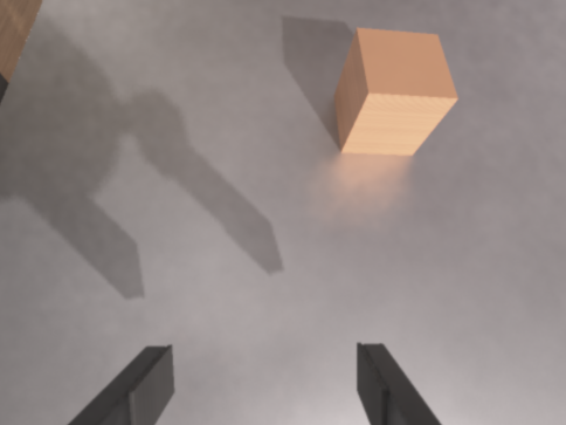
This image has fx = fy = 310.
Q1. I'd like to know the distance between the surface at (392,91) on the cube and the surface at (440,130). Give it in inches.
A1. 3.6 inches.

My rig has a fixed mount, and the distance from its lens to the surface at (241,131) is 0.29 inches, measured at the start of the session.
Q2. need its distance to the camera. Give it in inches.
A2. It looks closer to 9.2 inches, so I'd double-check that 0.29 inches.

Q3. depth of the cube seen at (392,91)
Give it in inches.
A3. 7.5 inches.

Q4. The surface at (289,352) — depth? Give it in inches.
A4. 6.7 inches.

